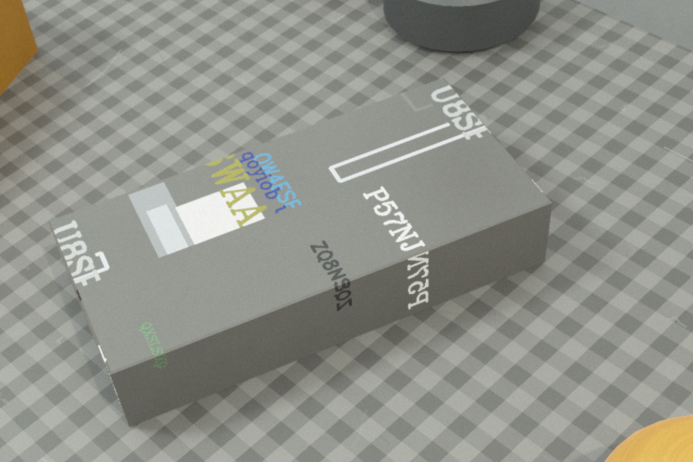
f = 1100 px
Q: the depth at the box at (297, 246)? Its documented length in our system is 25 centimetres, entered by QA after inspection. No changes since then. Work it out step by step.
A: True size ≈ 25.0 cm (your figure)
Edge pixels: (88, 324), (511, 156)
Apparent size = √((511 − 88)² + (324 − 156)²) = 455 px
Distance from the camera = focal length × true size / apparent size = 1100 × 25.0 / 455 = 60.4 cm
